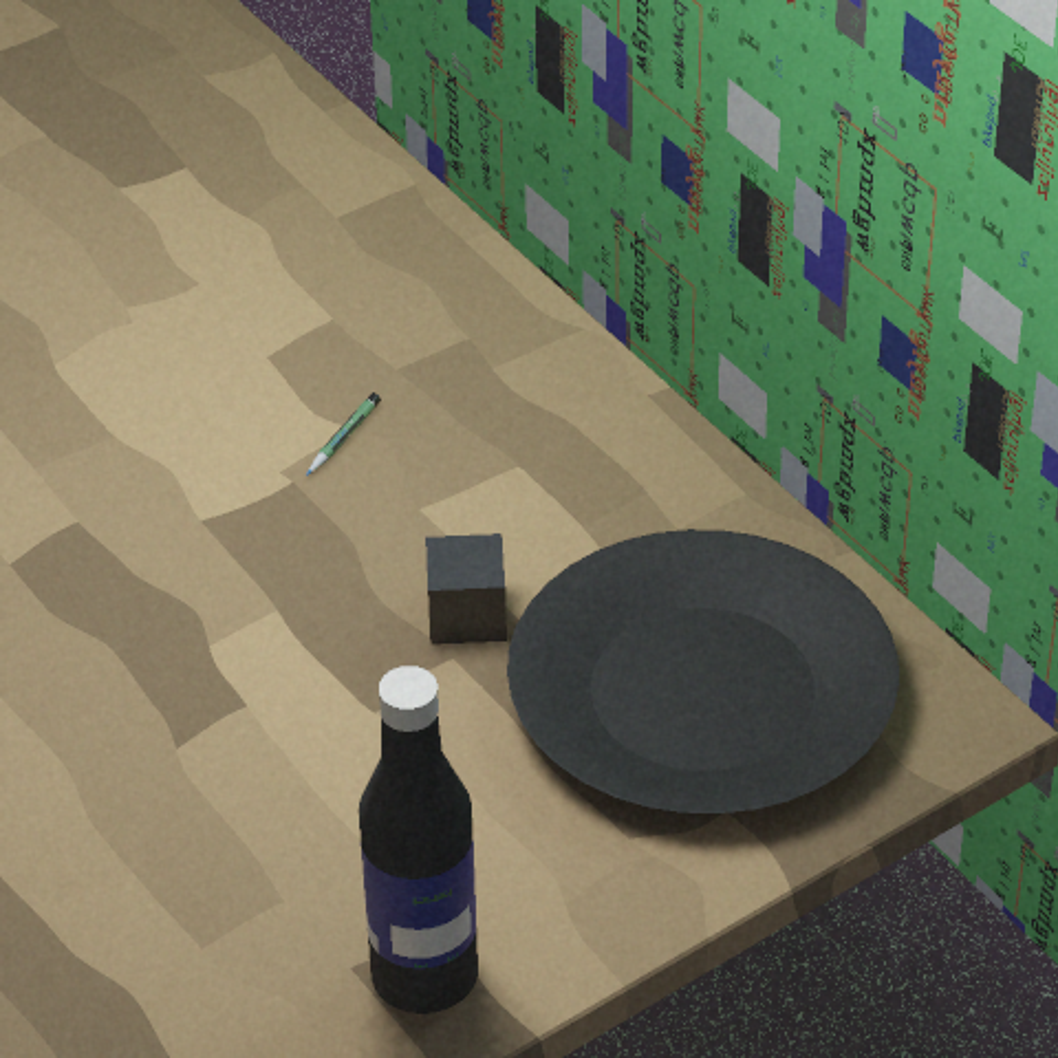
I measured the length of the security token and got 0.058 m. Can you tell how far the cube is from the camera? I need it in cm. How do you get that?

Physical size ≈ 6.5 cm
Opposite edges: (463, 537), (469, 643)
Size in pixels = √((469 - 463)² + (643 - 537)²) = 106 px
Focal length ≈ 3330 px
Distance = focal length × physical size / size in pixels = 3330 × 6.5 / 106 = 204.2 cm
